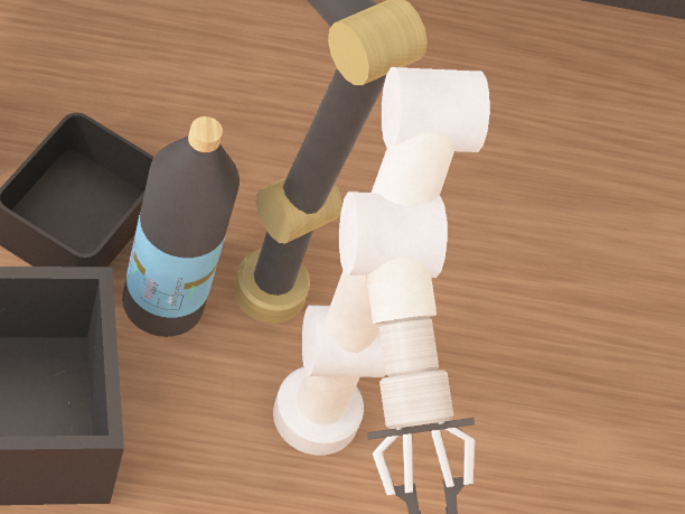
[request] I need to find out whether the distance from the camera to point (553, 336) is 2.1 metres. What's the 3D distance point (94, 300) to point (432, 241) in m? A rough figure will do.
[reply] approximately 0.5 metres
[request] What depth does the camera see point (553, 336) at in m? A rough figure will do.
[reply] approximately 2.2 metres
